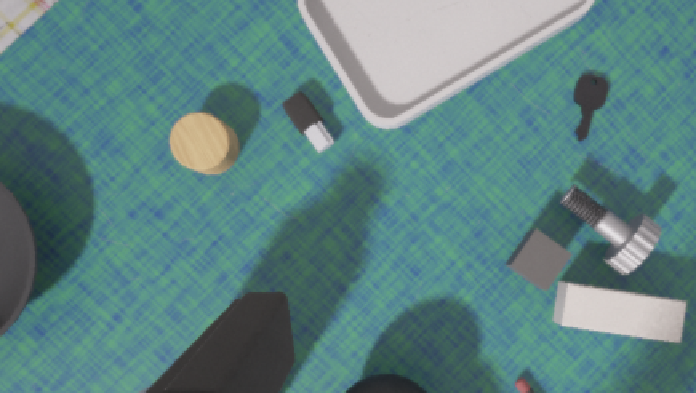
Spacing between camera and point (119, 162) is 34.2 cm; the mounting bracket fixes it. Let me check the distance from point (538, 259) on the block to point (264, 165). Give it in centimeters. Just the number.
14.2
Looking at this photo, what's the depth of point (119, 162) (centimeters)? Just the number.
34.2
